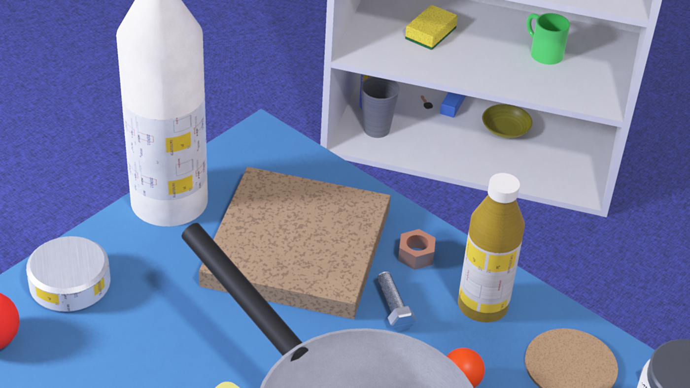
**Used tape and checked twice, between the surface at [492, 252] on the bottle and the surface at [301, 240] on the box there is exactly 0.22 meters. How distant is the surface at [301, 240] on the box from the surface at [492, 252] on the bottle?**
0.22 meters.

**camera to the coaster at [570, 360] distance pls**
1.3 meters.

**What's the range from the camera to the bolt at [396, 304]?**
1.32 meters.

